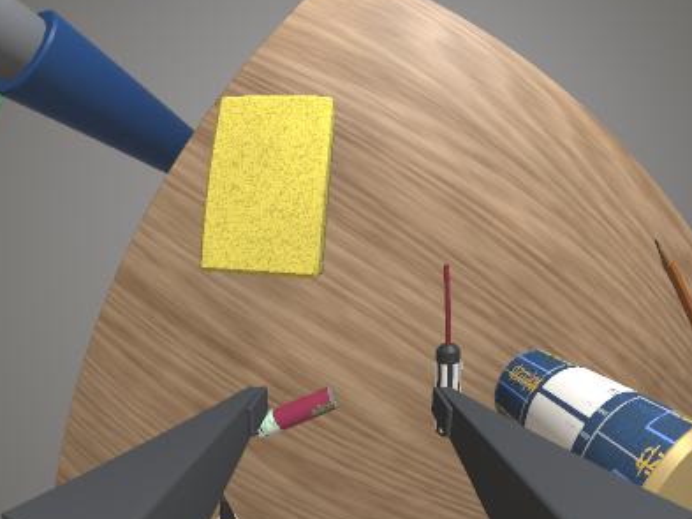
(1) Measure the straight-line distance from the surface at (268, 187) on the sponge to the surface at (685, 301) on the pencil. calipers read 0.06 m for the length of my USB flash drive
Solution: 0.319 m
